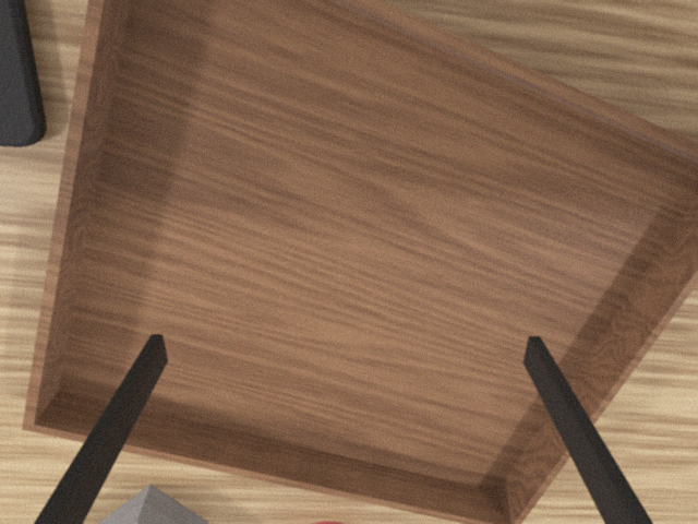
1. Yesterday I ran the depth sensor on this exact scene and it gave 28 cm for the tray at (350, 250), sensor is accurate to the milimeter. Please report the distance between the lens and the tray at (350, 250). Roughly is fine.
28 cm.
